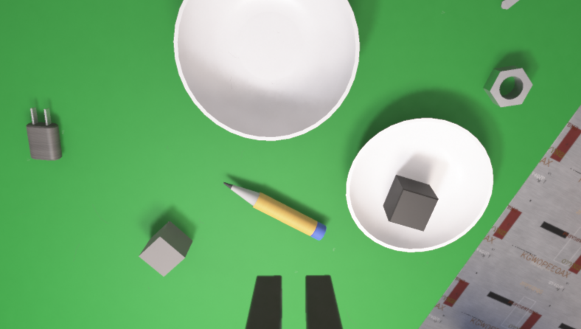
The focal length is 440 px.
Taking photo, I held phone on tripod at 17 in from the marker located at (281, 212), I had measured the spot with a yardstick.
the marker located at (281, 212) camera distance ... 17 in
